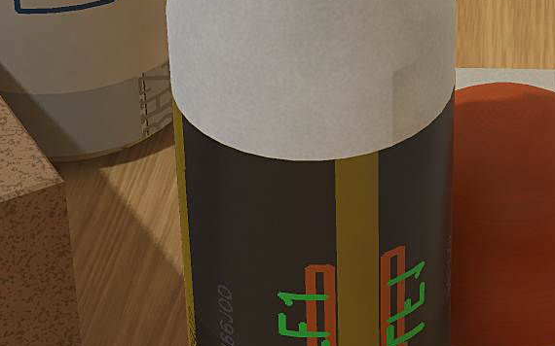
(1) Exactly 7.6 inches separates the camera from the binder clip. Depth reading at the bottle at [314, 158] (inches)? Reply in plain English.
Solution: The z-distance from the camera to the bottle at [314, 158] is 15.6 inches.
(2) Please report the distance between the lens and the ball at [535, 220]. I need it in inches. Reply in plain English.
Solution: Along the camera's viewing axis, the ball at [535, 220] is 18 inches out.
